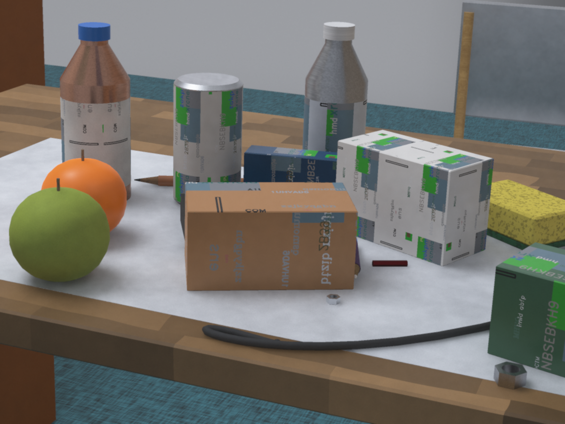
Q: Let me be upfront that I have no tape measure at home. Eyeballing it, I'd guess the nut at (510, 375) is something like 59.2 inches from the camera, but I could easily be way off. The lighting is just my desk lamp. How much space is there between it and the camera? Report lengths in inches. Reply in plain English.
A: I'd say 30.3 inches.
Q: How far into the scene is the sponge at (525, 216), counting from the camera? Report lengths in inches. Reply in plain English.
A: 40.2 inches, roughly.
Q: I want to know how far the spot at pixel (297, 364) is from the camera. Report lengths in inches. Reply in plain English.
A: 31.4 inches or so.
